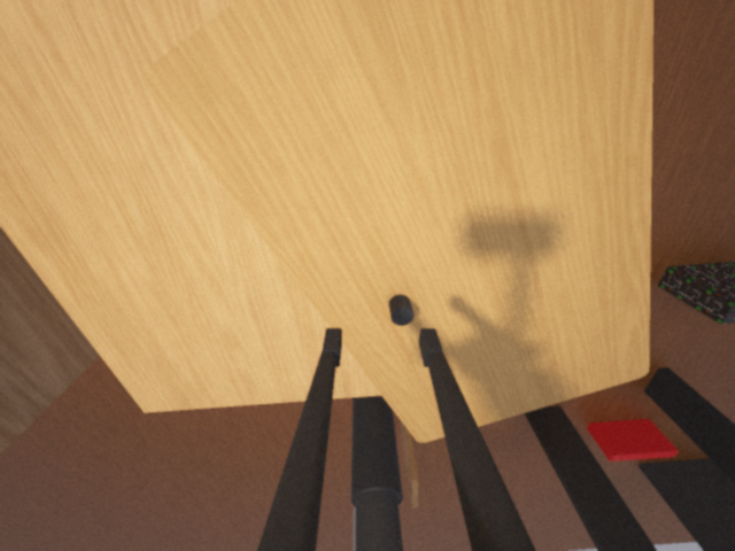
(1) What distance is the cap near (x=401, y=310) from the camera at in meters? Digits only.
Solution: 0.28
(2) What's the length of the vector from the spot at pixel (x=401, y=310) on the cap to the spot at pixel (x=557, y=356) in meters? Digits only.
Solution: 0.222
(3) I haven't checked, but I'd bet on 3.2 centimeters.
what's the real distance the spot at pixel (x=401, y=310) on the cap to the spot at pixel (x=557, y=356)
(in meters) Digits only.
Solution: 0.222
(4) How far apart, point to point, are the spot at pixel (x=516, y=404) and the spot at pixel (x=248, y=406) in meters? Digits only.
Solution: 1.866
